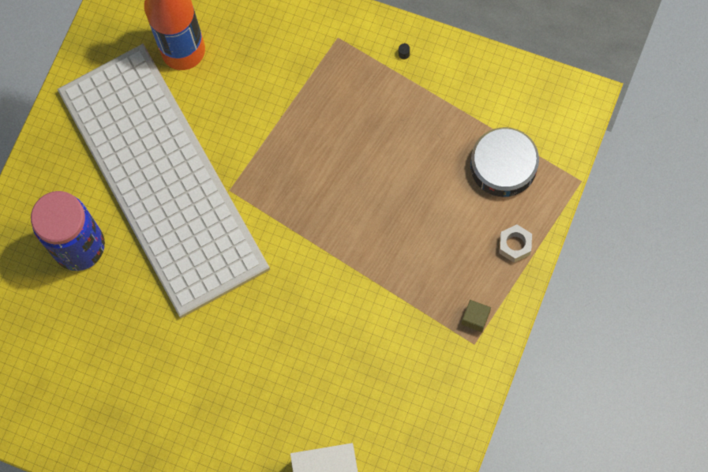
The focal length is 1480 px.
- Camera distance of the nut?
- 1.87 m.
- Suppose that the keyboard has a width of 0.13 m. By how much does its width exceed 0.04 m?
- 0.09 m.
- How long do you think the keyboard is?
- 0.36 m.
